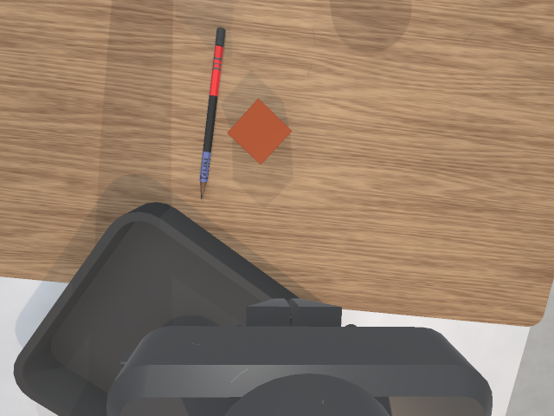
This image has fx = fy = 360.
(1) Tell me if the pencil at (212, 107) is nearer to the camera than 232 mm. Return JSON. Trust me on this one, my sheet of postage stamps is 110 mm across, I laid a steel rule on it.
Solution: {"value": false}
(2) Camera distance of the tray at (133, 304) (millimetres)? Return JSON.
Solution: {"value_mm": 358}
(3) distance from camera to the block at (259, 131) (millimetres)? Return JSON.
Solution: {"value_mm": 293}
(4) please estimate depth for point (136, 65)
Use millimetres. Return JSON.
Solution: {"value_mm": 318}
